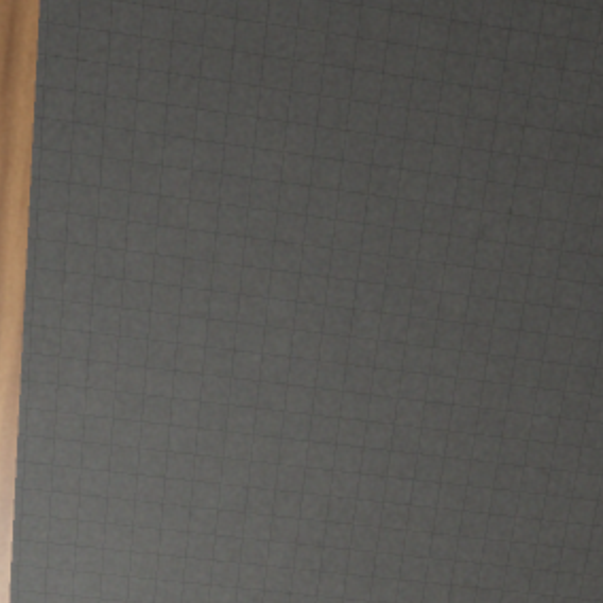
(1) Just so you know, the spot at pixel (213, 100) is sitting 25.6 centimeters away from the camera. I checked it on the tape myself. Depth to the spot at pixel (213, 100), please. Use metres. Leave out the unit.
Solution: 0.256
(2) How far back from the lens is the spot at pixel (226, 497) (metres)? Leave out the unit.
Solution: 0.27
